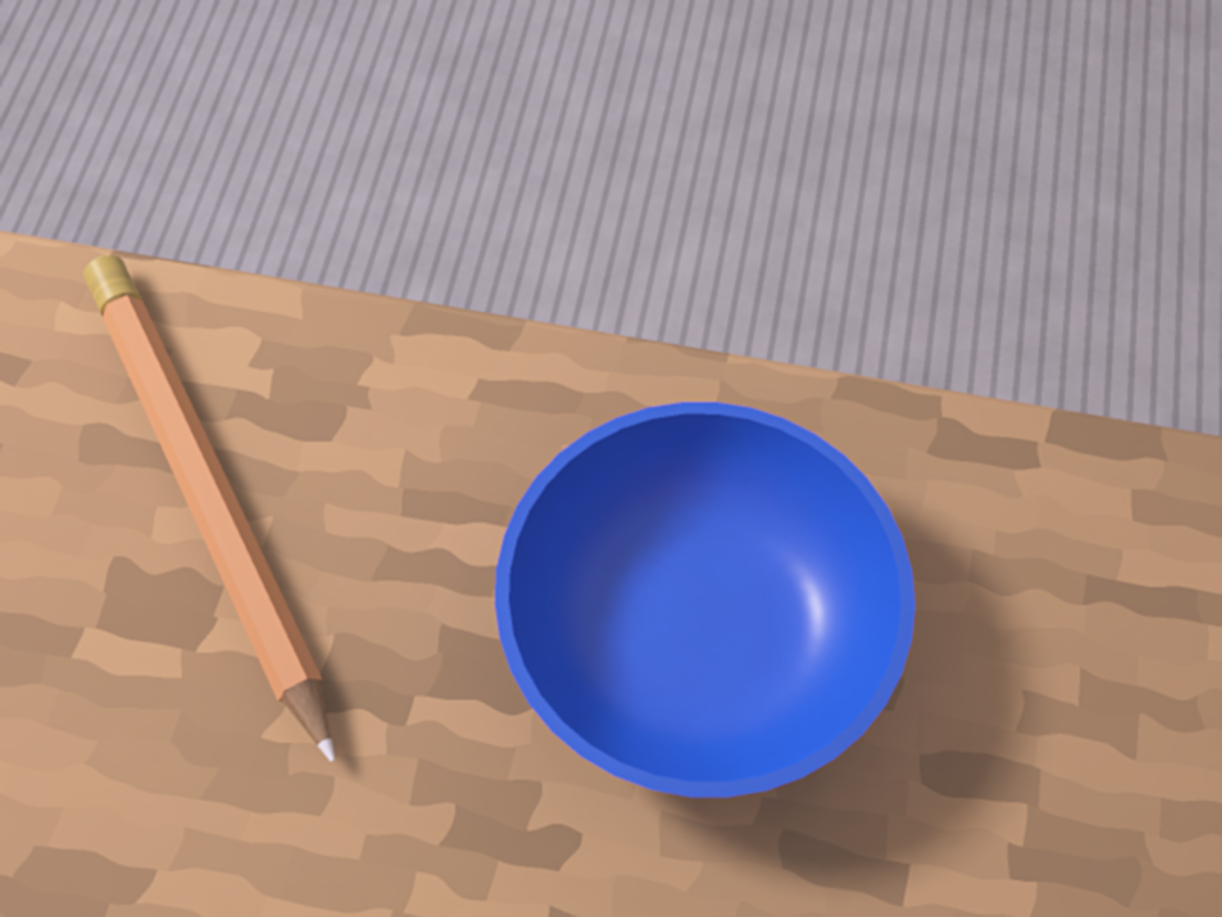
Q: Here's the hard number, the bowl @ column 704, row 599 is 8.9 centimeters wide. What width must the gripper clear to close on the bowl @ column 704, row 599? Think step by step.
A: True span: about 8.9 cm (given)
There's nothing to calculate: the width is 8.9 cm.
